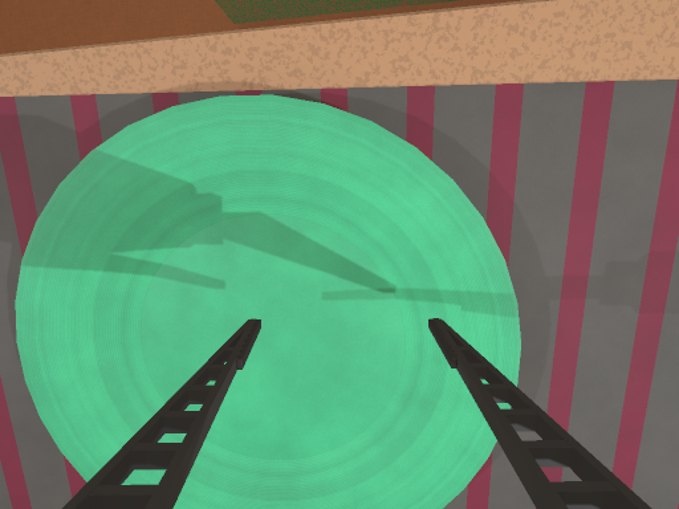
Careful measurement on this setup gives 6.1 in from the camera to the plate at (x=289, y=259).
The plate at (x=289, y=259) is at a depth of 6.1 in.
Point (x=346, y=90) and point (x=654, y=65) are 4.4 in apart.
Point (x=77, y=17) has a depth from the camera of 30.9 in.
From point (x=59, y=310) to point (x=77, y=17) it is 36.3 in.
